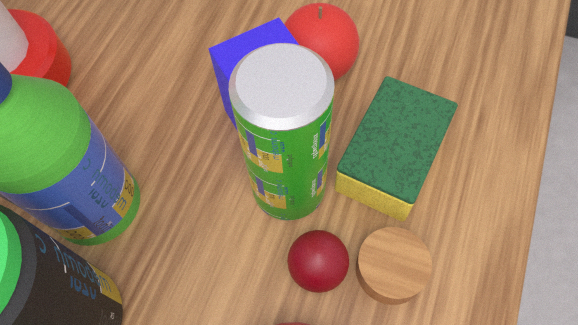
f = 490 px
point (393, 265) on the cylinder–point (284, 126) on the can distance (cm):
13.5
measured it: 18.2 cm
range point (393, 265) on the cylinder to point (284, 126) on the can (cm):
18.2
